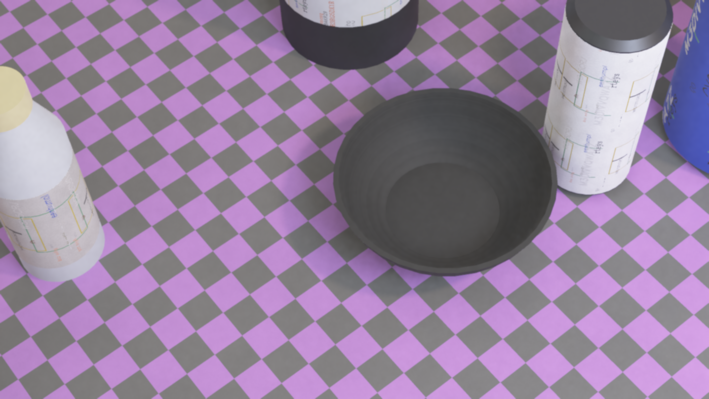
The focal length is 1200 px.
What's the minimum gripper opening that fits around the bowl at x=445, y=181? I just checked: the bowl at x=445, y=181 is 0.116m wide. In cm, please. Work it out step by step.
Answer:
Physical span = 11.6 cm (given)
Answer: 11.6 cm
